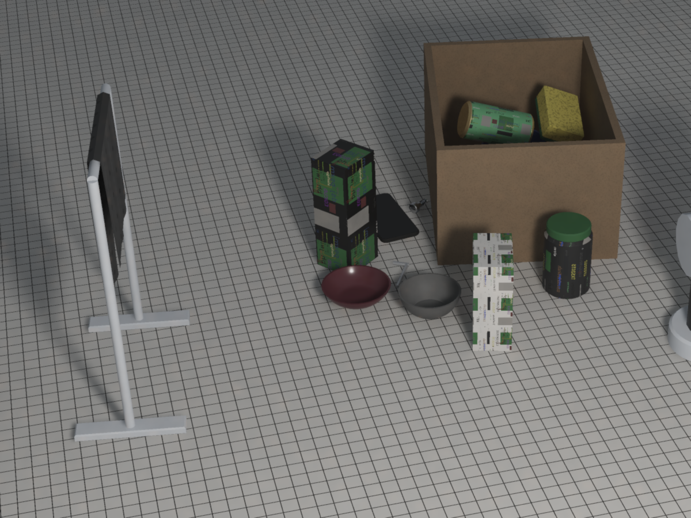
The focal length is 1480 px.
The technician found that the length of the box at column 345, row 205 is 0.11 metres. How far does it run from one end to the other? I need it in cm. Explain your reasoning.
Actual size = 11.0 cm (as stated)
So the length is 11.0 cm.
